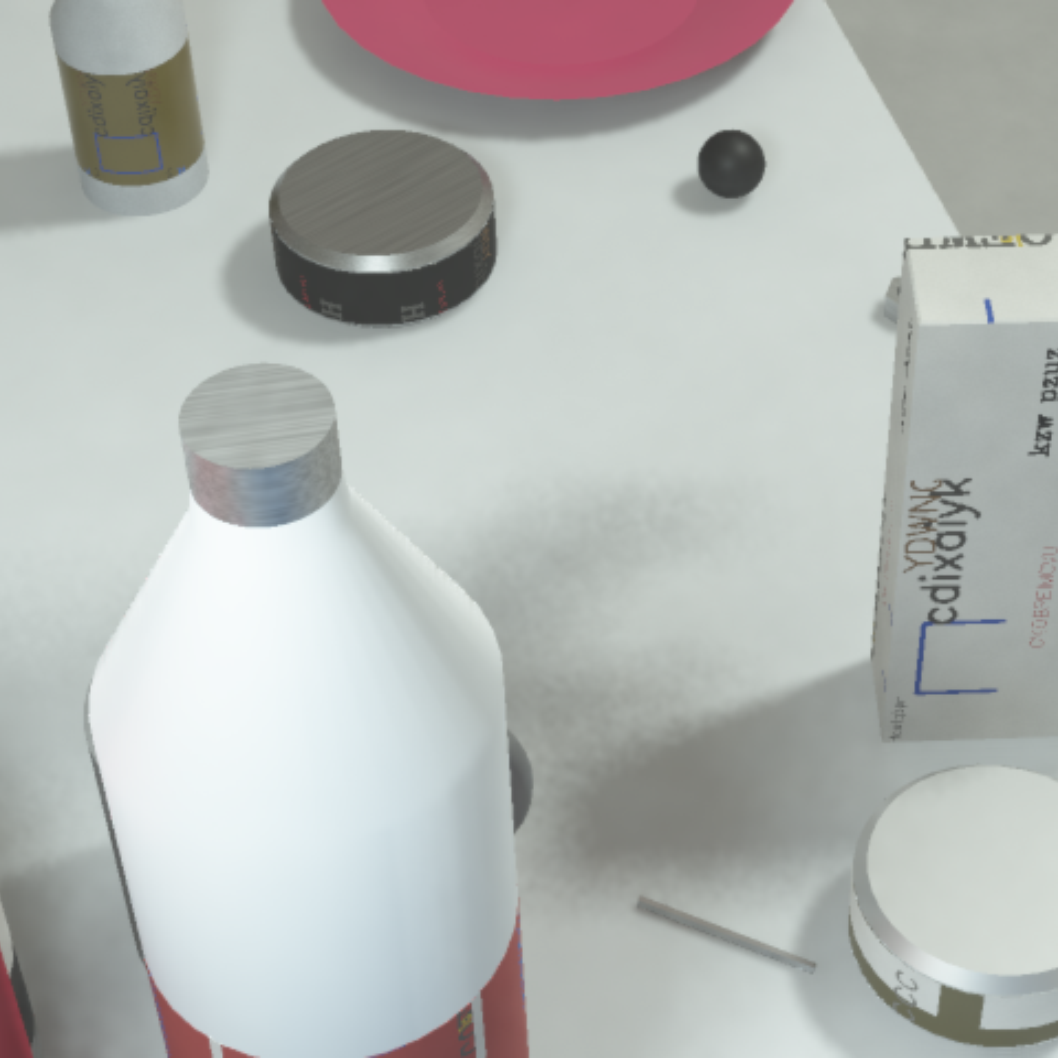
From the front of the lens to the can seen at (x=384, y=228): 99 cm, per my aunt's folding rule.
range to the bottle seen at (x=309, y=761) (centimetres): 53
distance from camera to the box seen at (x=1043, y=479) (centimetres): 78
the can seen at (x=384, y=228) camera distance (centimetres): 99
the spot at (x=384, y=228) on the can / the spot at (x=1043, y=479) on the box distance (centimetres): 32
